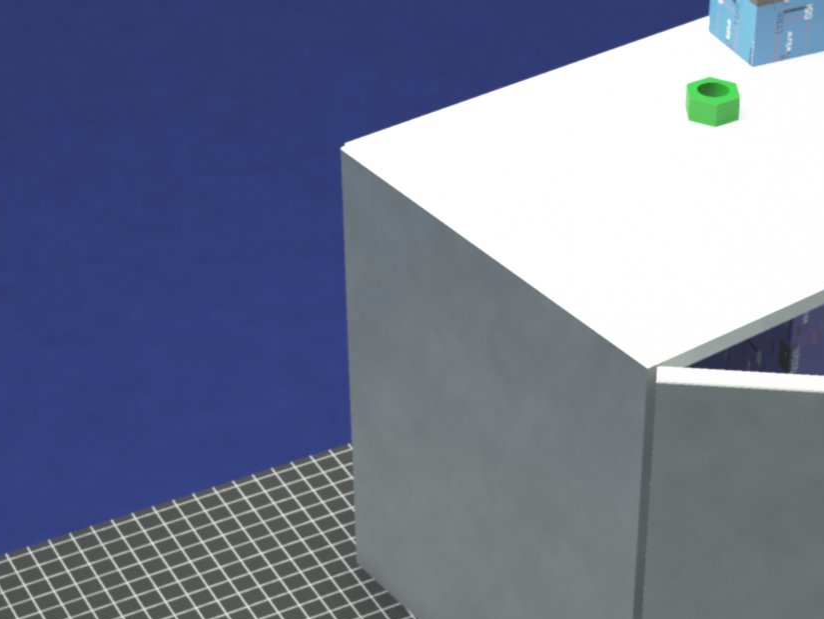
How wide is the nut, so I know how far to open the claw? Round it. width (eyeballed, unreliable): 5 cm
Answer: 3 cm.
